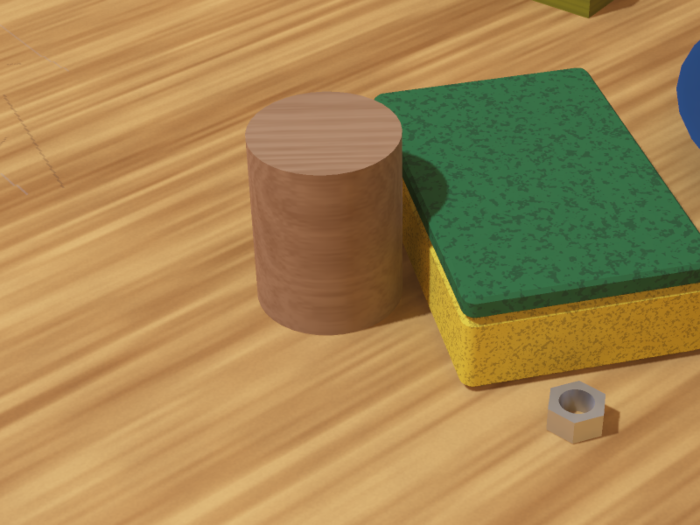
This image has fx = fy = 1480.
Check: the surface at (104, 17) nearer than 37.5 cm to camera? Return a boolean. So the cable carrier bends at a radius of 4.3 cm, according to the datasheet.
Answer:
False.
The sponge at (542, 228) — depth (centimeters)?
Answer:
36.2
